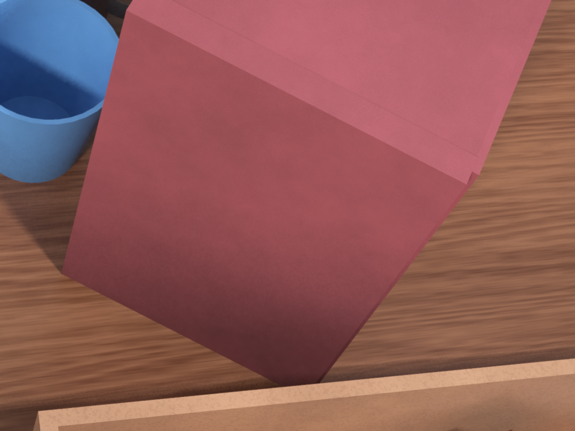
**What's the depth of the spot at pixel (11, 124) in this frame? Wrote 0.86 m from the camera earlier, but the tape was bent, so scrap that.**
About 0.757 m

